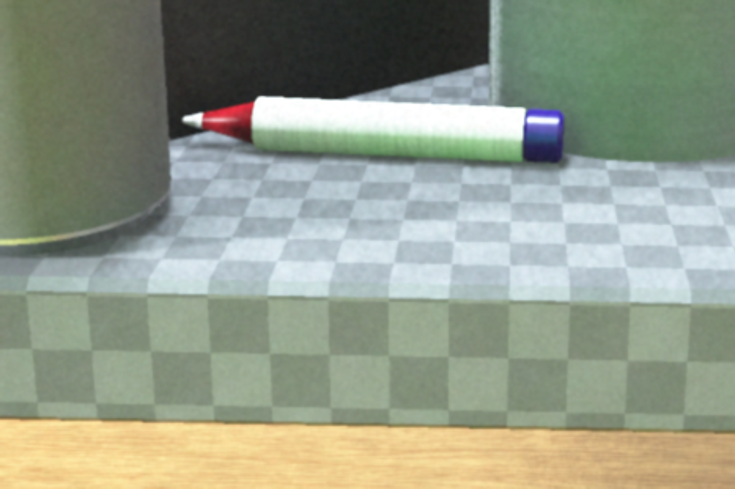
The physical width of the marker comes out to 1.2 centimetres.
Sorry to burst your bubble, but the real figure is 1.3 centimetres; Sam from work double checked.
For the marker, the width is 1.3 centimetres.
